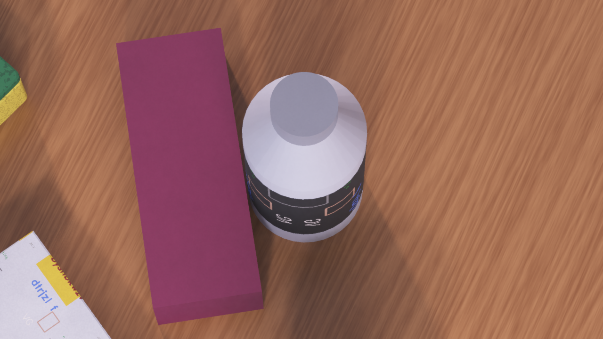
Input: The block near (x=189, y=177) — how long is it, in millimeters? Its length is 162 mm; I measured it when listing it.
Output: 162
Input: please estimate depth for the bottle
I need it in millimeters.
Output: 1075
